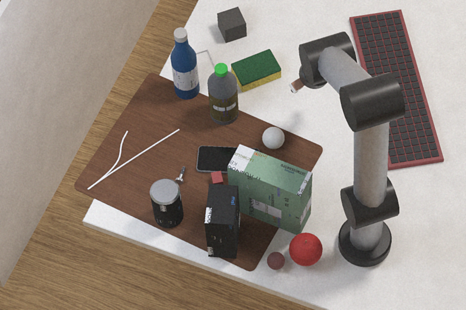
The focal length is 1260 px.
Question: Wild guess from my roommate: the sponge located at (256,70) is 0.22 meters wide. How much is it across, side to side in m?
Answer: about 0.07 meters

